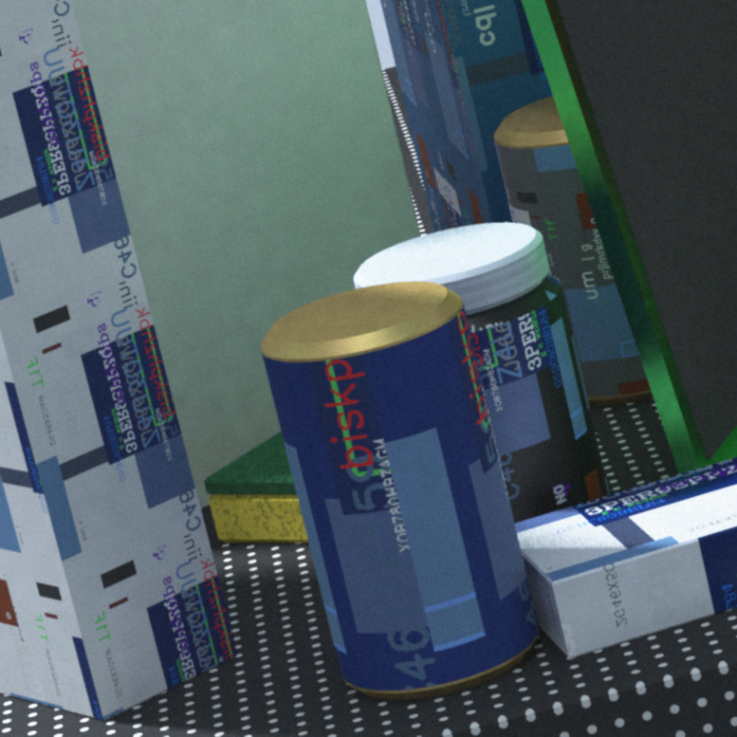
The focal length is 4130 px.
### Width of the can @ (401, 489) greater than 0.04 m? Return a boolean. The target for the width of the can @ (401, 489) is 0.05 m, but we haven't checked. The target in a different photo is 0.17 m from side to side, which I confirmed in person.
True

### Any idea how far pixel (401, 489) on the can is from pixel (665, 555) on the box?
Approximately 0.09 m

